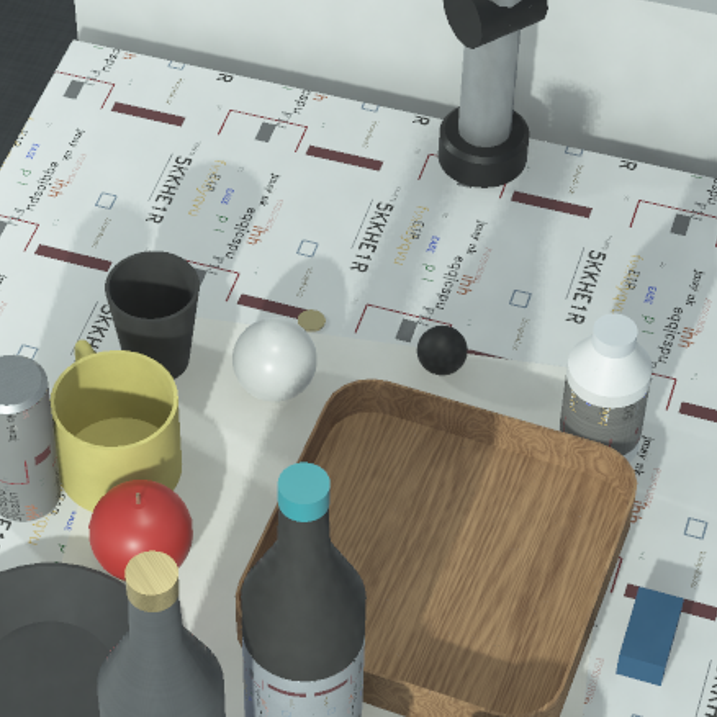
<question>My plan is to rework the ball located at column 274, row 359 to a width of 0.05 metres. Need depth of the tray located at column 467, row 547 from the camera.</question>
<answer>1.7 metres.</answer>
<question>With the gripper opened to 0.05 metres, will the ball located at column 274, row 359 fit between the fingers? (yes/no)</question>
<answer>No.</answer>
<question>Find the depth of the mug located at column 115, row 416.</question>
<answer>1.8 metres.</answer>
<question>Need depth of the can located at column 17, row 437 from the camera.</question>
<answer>1.68 metres.</answer>
